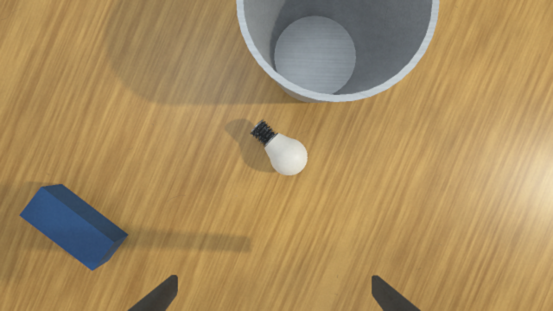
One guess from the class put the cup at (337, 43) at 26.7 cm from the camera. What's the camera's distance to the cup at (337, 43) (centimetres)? about 21.7 cm
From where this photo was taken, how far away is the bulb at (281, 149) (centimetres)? about 19.9 cm
